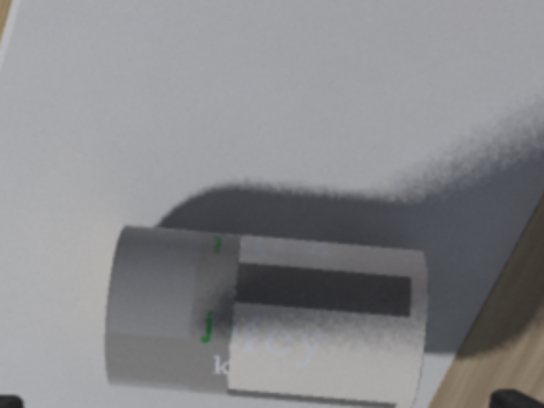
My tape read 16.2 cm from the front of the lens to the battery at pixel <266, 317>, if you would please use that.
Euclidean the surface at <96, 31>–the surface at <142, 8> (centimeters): 0.9
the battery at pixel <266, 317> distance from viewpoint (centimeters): 16.2
